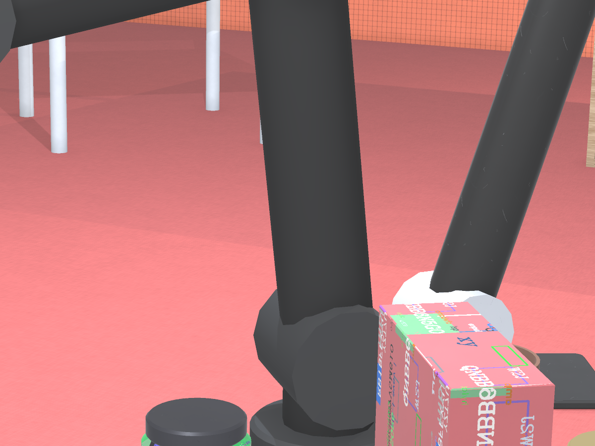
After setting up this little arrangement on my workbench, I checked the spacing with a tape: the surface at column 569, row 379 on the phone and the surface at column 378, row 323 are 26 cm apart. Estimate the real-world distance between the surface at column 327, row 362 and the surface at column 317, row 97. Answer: around 16.5 cm
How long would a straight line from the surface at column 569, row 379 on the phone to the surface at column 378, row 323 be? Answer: 26 cm
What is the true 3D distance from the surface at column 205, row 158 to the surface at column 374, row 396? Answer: around 105.7 cm
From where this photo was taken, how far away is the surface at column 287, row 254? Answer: around 93.6 cm
